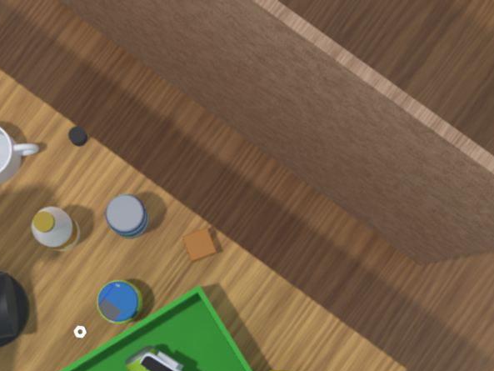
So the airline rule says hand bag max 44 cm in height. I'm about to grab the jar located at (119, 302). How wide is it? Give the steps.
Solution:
Depth ≈ 184.0 cm
Opposite edges: (97, 301), (142, 301)
Size in the image = 142 - 97 = 45 px
Focal length ≈ 1190 px
True size = depth · size in the image / focal length = 184.0 · 45 / 1190 = 7.0 cm
